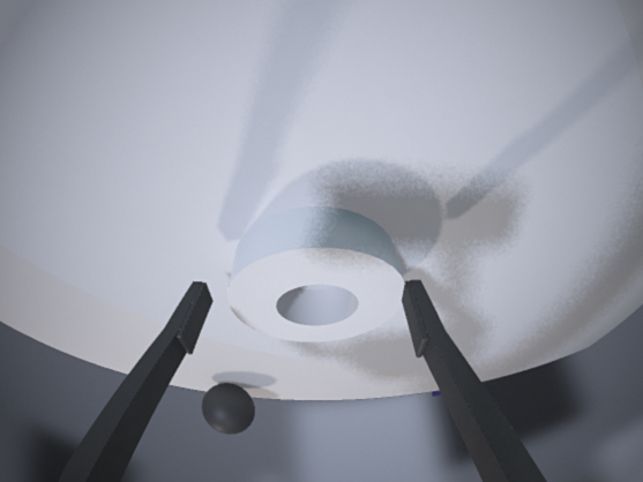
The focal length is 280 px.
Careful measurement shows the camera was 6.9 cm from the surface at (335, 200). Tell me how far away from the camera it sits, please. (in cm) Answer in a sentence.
The surface at (335, 200) sits 6.9 cm from the camera.
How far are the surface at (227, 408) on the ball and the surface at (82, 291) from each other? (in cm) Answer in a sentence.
The 3D distance between the surface at (227, 408) on the ball and the surface at (82, 291) comes to 12.4 cm.
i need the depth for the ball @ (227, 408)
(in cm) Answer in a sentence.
Measured from the camera, the ball @ (227, 408) is 16.5 cm away.
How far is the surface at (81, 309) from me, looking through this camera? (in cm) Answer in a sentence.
The camera is separated from the surface at (81, 309) by 11.4 cm.
